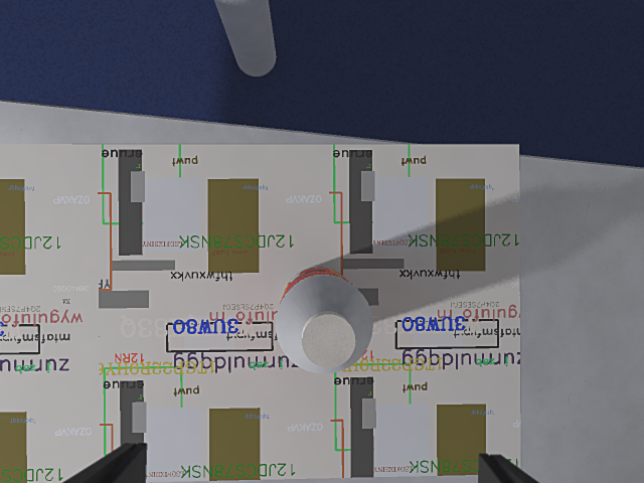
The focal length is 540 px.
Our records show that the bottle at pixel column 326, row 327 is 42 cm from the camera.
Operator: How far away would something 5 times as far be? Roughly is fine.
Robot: 210 cm
